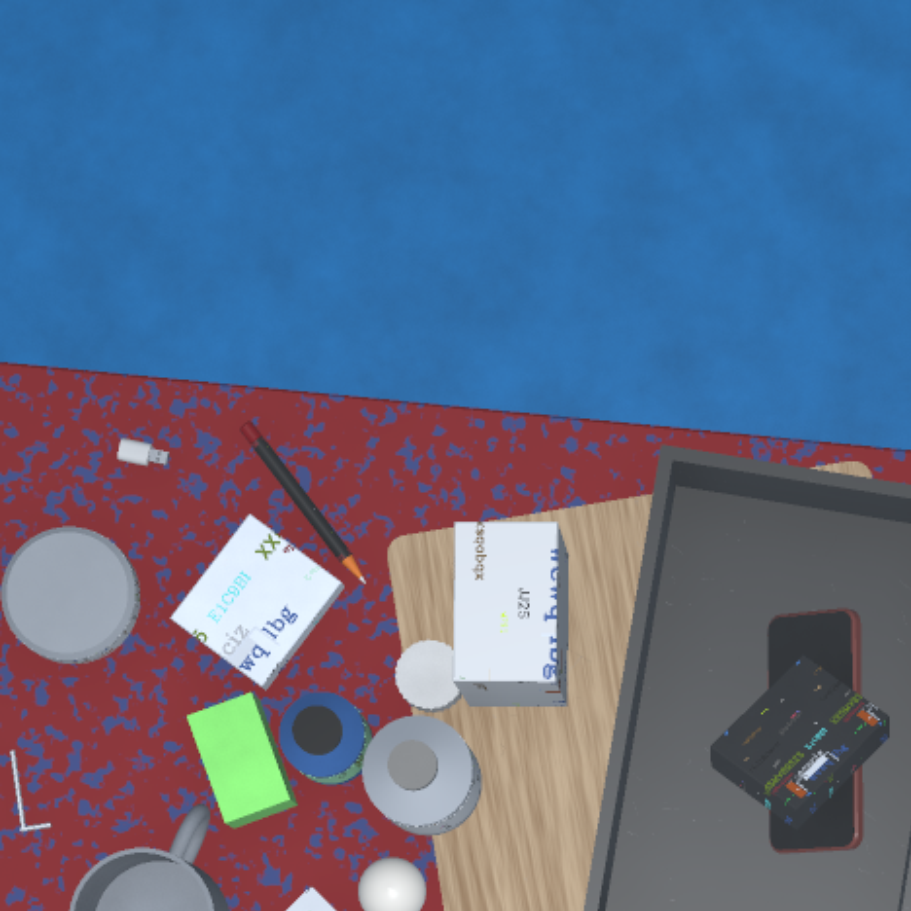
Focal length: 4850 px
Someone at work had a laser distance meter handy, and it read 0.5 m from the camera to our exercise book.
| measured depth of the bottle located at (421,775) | 2.9 m. |
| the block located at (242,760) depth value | 3 m. |
